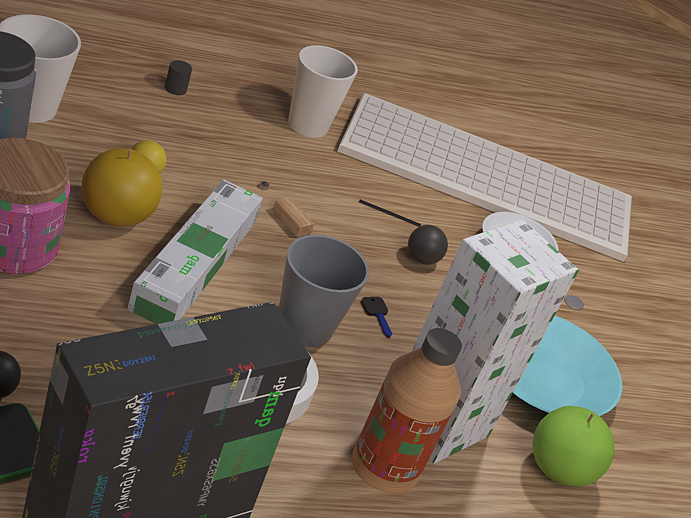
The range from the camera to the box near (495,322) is 101 cm.
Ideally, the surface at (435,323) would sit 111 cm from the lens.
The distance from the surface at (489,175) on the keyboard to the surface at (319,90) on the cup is 23 cm.
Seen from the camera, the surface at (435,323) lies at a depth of 106 cm.
